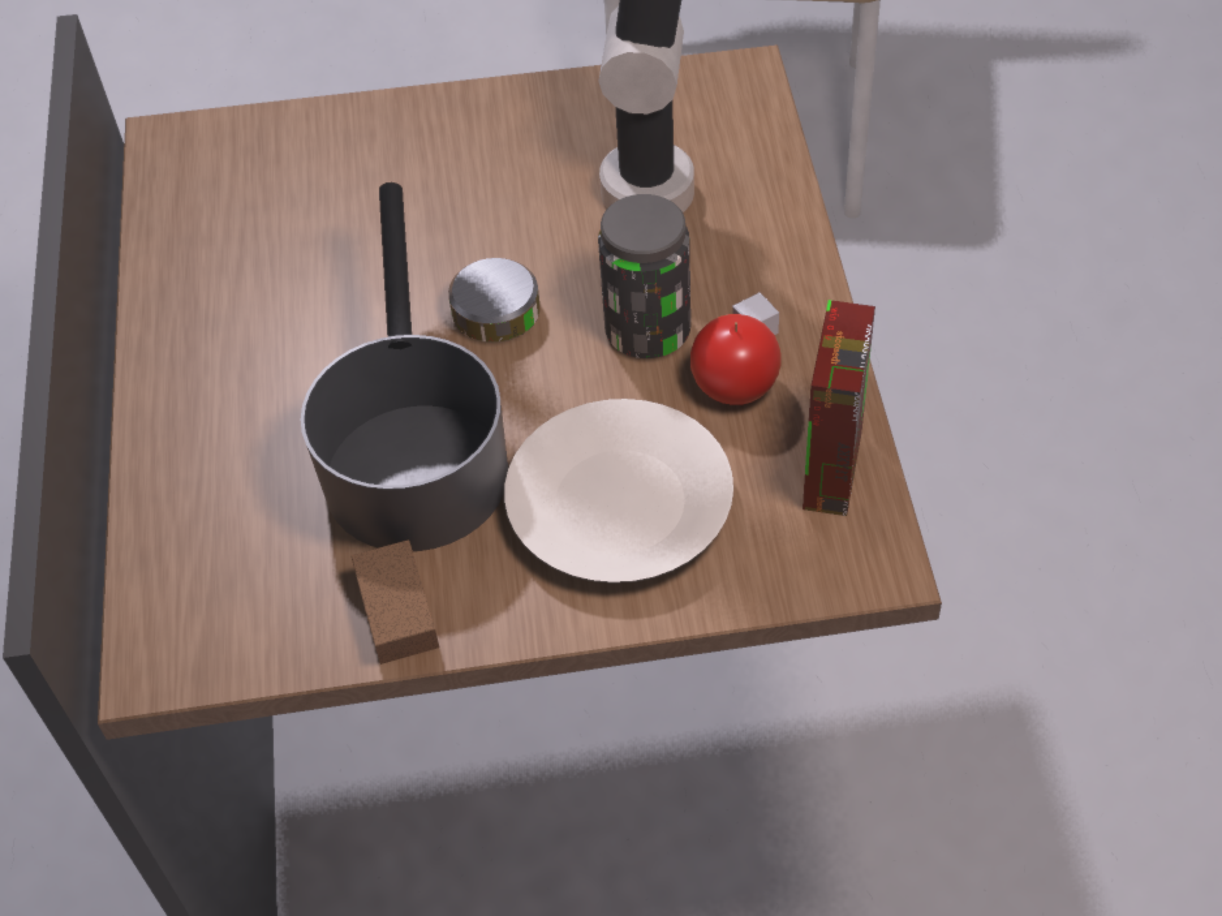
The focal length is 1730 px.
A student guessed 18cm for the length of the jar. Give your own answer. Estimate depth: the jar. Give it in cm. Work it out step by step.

True size ≈ 15.4 cm
Edge pixels: (640, 194), (651, 358)
Size in the image = √((651 - 640)² + (358 - 194)²) = 164 px
Distance = focal length × true size / size in the image = 1730 × 15.4 / 164 = 162.5 cm
